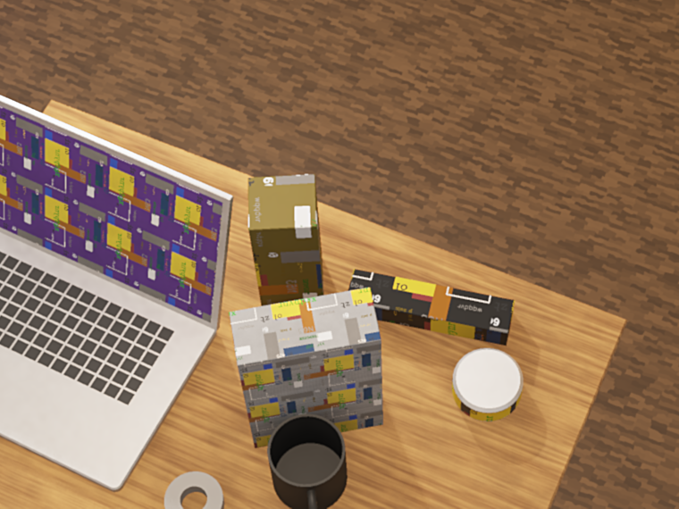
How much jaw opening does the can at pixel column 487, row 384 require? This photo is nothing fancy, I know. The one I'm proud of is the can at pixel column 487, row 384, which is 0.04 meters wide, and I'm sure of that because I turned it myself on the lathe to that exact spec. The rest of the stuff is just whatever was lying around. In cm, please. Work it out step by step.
Physical size ≈ 4.0 cm (as stated)
So the width is 4.0 cm.
